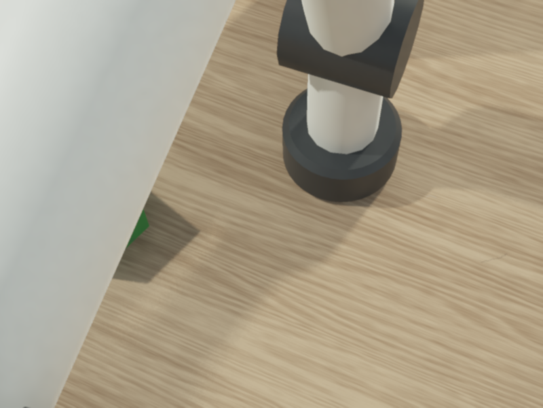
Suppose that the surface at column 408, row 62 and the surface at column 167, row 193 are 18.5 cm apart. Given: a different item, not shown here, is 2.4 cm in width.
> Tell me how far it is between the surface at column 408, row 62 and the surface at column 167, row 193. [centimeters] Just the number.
18.5
